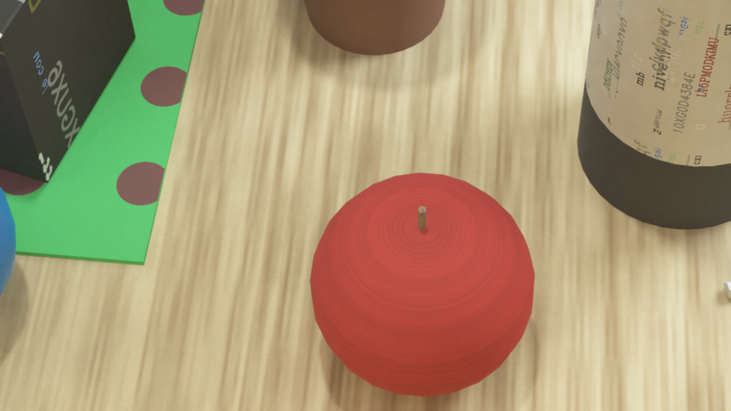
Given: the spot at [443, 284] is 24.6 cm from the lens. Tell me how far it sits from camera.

24.6 cm.

